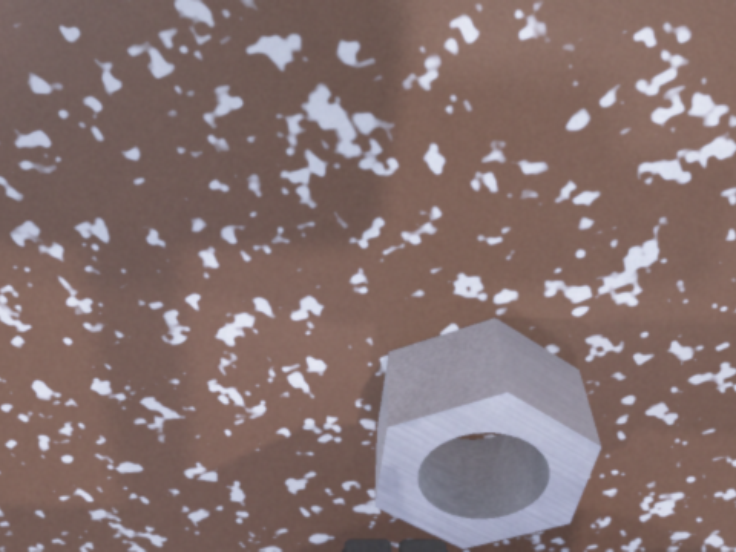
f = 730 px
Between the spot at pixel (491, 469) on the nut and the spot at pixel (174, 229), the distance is 8 cm.
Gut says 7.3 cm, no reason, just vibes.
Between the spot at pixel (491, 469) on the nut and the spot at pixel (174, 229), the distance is 8 cm.
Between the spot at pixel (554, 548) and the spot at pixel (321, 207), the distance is 11 cm.
